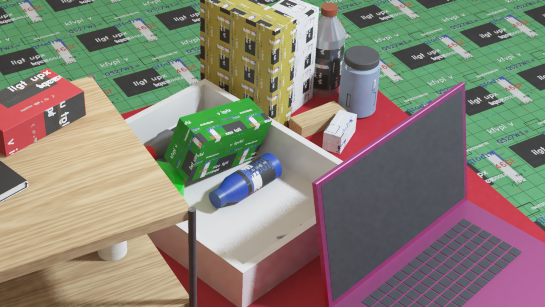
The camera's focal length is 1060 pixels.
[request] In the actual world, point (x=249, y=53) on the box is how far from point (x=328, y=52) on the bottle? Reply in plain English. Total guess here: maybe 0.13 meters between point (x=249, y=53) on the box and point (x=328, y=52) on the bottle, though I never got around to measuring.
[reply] Somewhere around 0.19 meters.
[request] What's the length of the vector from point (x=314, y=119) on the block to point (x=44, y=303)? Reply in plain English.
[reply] approx 0.72 meters
